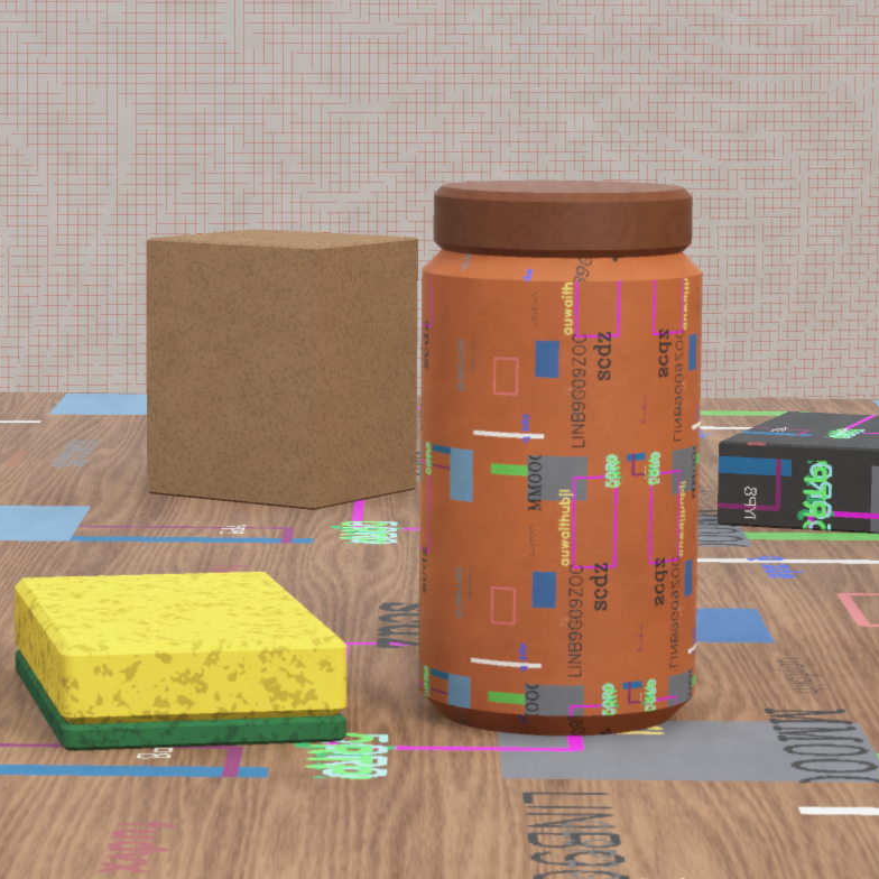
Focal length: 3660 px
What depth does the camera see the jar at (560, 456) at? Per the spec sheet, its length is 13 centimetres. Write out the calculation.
Actual size = 13.0 cm (as stated)
Opposite edges: (557, 734), (563, 181)
Size in the image = √((563 - 557)² + (734 - 181)²) = 553 px
Distance = focal length · actual size / size in the image = 3660 · 13.0 / 553 = 86.0 cm
